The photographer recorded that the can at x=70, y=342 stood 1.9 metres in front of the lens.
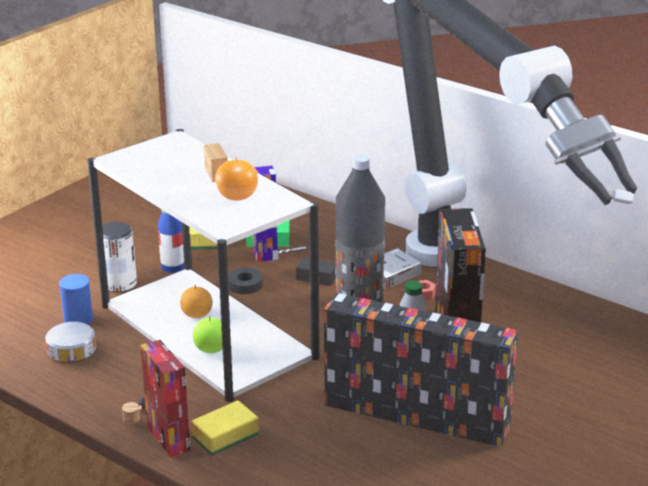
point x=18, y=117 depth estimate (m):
2.2
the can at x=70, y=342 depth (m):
1.9
